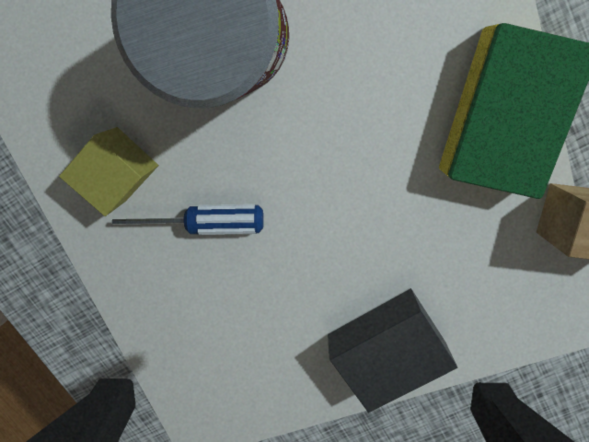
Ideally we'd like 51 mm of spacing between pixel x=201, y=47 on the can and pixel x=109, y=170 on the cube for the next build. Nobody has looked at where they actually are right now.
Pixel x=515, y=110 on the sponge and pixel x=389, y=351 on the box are 179 mm apart.
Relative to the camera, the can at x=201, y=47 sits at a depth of 211 mm.
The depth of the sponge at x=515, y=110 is 290 mm.
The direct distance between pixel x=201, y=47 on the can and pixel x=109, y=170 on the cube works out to 128 mm.
